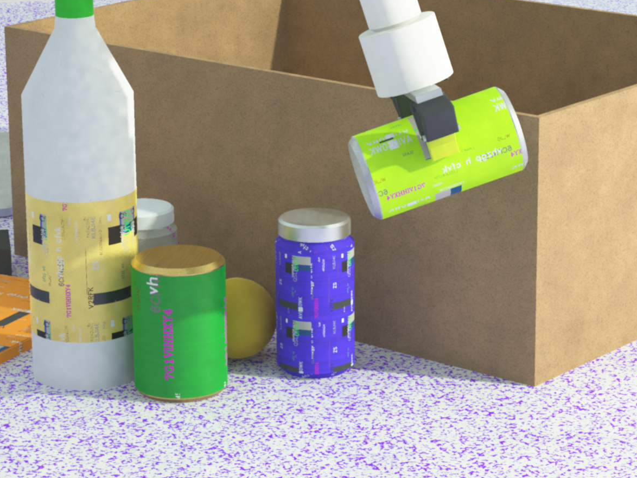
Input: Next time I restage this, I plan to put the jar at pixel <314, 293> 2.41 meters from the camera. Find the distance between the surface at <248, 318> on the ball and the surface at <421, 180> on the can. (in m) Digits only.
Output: 0.25
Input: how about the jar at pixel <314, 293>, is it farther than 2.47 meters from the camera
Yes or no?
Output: no
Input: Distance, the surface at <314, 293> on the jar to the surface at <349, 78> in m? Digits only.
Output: 0.61
